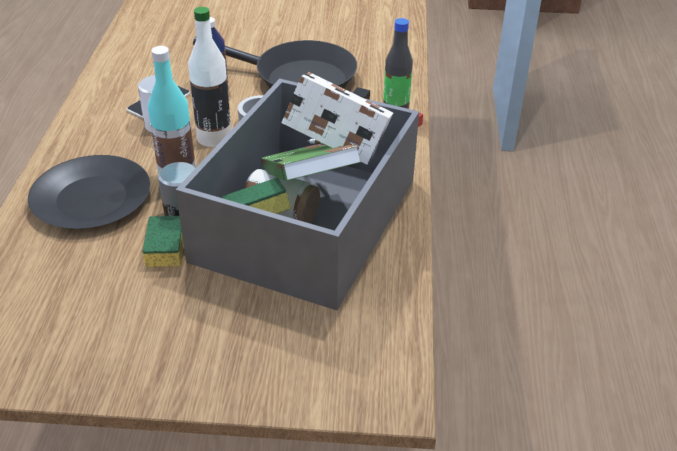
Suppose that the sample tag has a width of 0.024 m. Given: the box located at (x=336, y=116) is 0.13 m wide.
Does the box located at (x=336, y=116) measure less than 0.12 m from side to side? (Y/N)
N

